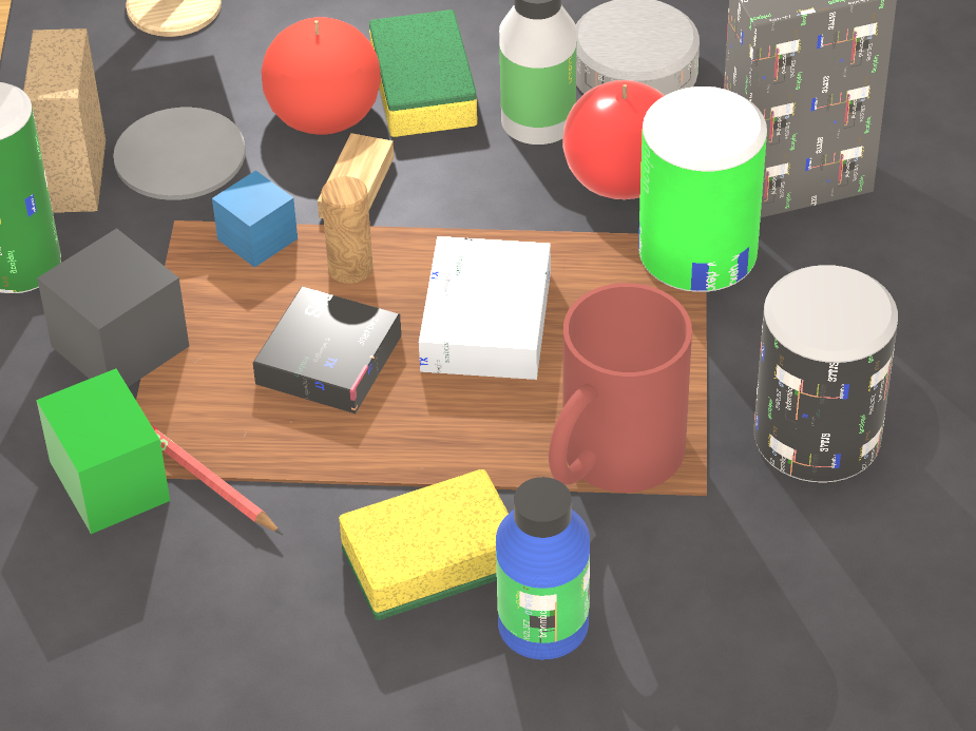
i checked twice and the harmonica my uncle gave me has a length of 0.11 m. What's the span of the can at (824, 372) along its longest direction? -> 0.13 m.
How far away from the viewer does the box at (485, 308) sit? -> 1.5 m.
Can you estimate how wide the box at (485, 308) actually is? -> 0.07 m.
